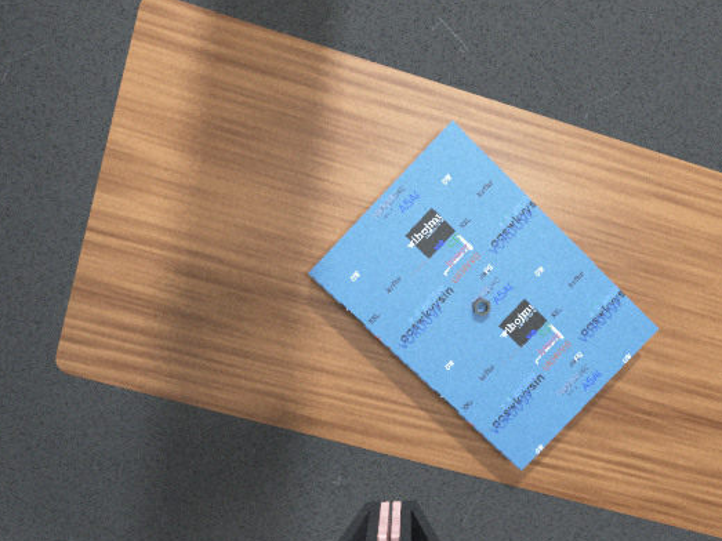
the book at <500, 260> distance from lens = 0.33 m
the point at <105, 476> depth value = 0.37 m
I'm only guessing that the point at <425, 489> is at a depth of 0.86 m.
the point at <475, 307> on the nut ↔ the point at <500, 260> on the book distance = 0.03 m
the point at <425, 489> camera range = 0.36 m
